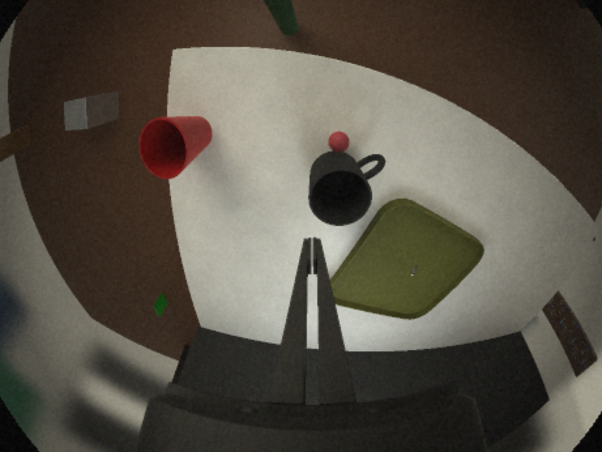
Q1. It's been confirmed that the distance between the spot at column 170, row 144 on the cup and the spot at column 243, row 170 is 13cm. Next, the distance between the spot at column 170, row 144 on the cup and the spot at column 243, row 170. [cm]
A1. 13cm

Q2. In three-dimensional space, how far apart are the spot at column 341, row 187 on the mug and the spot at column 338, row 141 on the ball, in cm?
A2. 8.6cm

